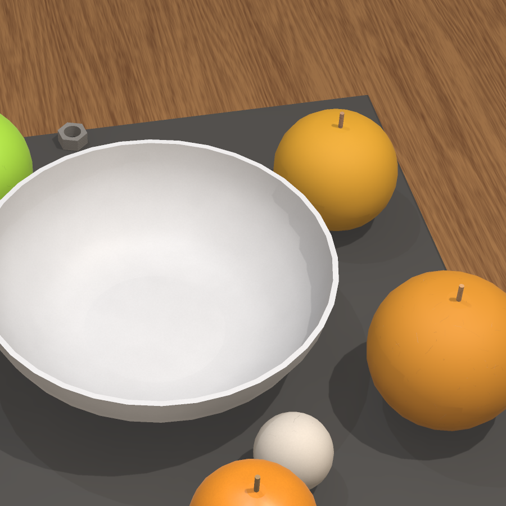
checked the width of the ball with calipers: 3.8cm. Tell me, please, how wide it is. 3.8cm
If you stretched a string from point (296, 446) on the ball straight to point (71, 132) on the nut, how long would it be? 29.3cm
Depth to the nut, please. 94.1cm
